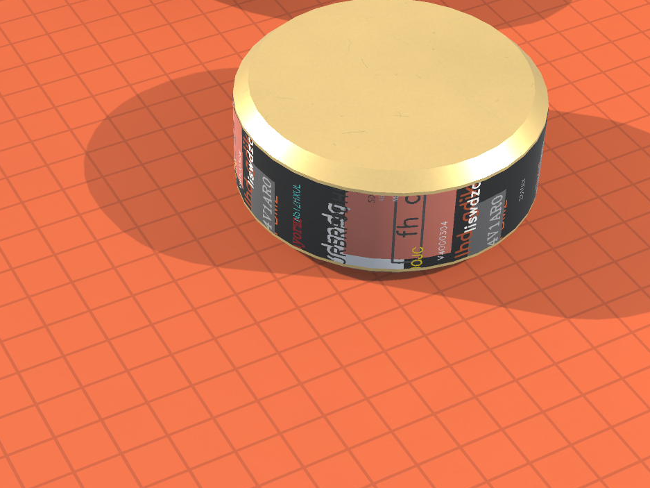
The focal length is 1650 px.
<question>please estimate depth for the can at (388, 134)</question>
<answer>42.3 centimetres.</answer>
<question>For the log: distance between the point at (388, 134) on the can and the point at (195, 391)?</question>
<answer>8.3 centimetres.</answer>
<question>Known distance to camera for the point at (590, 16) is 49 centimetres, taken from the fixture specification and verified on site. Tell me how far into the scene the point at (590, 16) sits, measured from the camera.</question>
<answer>49 centimetres.</answer>
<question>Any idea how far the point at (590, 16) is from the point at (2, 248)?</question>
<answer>19.1 centimetres.</answer>
